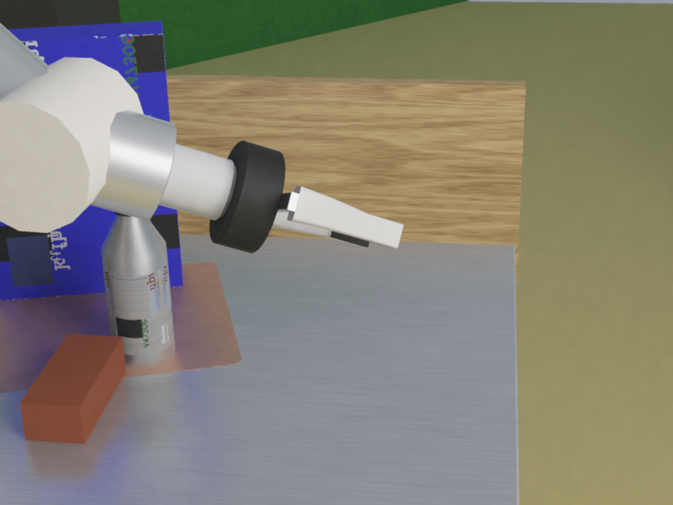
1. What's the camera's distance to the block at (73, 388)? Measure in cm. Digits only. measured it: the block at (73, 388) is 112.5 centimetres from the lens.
112.5
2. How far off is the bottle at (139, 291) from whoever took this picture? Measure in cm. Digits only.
119.5
